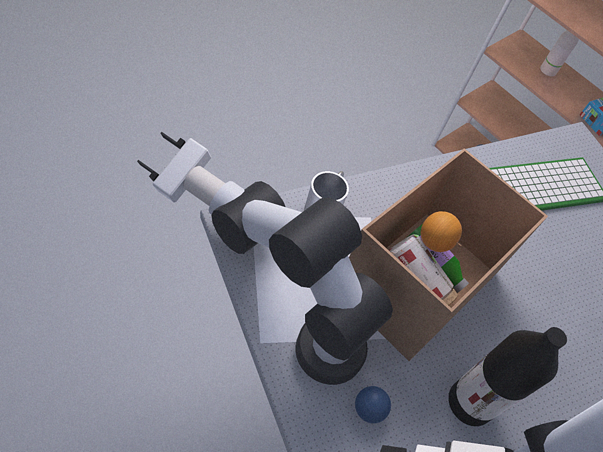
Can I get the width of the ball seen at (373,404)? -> I'd estimate 6.1 centimeters.
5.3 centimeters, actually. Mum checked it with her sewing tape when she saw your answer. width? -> 5.3 centimeters wide.
